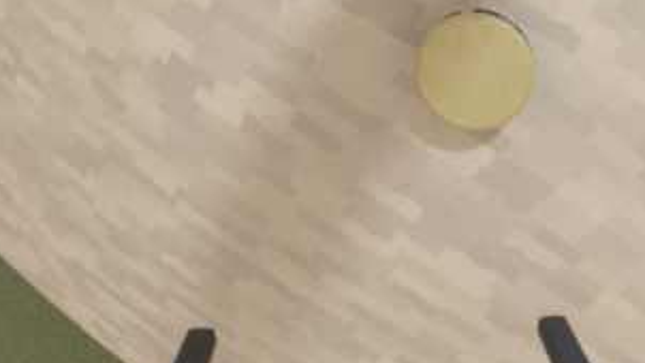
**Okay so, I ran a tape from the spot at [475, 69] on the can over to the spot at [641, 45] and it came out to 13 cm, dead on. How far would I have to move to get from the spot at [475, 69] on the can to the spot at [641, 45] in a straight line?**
13 cm

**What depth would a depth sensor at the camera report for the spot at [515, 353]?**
45.9 cm

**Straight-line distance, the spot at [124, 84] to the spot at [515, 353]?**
47 cm

